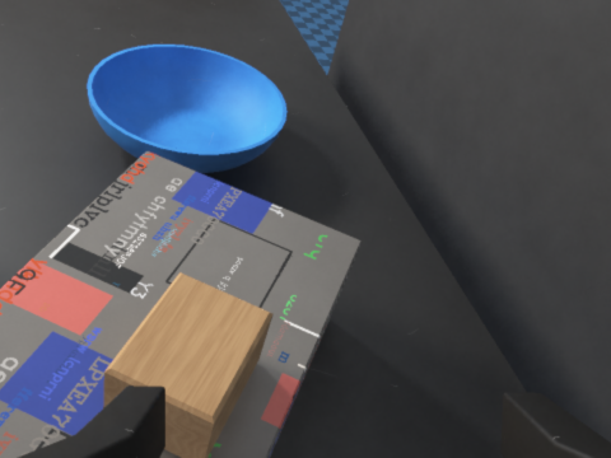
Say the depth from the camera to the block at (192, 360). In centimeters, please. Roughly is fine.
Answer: 22cm
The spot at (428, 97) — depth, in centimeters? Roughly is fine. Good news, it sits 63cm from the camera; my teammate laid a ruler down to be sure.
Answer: 63cm
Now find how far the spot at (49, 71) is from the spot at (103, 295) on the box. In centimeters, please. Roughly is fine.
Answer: 31cm
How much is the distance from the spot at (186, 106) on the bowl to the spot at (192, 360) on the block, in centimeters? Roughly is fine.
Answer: 33cm
